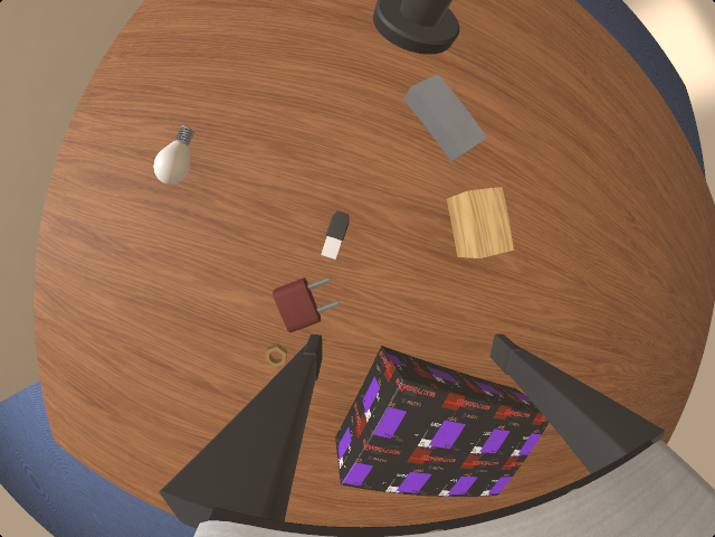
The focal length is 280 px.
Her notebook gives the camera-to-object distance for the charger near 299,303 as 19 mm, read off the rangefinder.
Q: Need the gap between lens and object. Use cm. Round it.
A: I think there's been a mix-up: it looks like 19 cm, not 19 mm.
